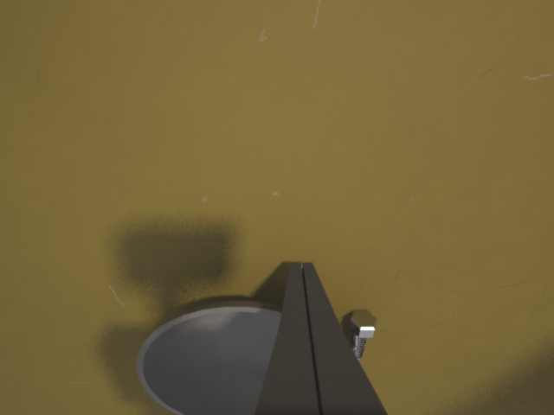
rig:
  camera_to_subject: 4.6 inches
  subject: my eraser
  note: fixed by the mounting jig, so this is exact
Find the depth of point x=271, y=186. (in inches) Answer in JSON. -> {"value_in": 4.5}
